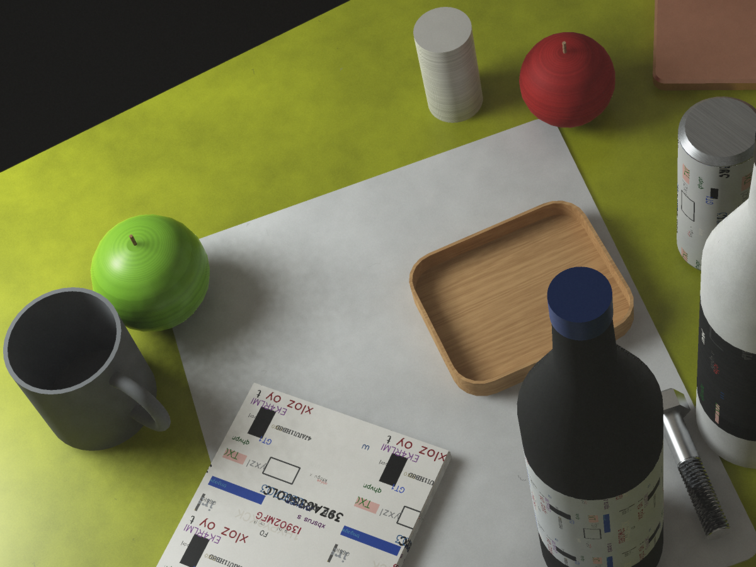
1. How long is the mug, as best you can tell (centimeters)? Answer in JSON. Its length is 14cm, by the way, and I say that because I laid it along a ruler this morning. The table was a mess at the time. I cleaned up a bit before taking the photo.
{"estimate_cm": 14}
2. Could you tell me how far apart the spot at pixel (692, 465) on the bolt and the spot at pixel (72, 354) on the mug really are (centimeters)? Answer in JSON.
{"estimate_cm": 53}
